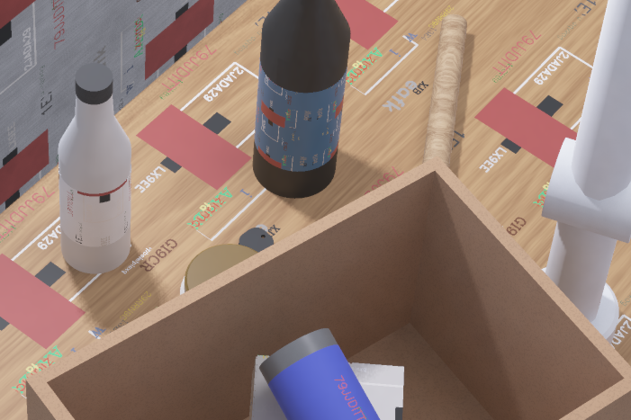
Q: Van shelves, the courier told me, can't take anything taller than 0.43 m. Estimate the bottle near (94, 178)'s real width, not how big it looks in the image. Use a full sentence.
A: In reality, the bottle near (94, 178) is 0.06 m wide.
